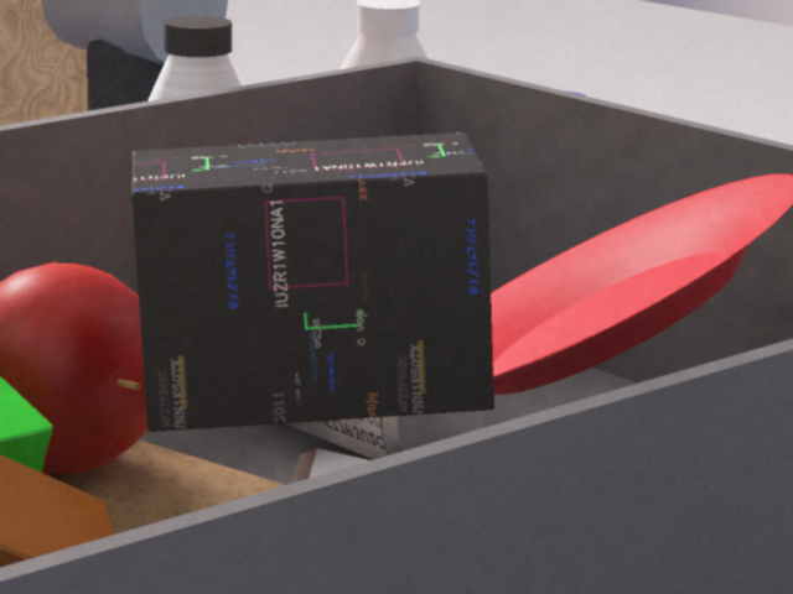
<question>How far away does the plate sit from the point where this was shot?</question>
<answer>Approx. 102.8 centimetres.</answer>
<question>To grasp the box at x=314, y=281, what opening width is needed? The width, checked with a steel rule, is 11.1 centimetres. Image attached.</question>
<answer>11.1 centimetres.</answer>
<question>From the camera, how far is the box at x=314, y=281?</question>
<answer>Approx. 86.1 centimetres.</answer>
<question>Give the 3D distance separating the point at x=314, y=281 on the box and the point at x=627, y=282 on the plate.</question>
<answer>Approx. 17.7 centimetres.</answer>
